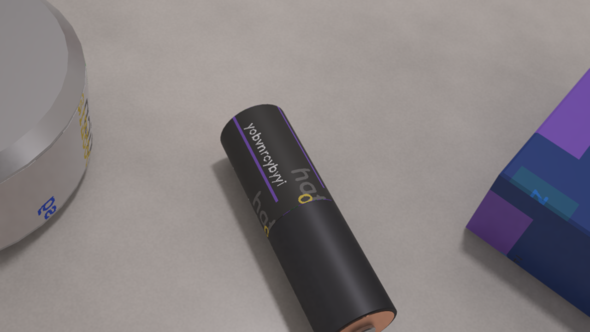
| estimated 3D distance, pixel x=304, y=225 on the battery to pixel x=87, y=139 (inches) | 3 |
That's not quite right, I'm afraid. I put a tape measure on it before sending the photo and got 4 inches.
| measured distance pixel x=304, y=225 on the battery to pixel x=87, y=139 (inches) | 4 |
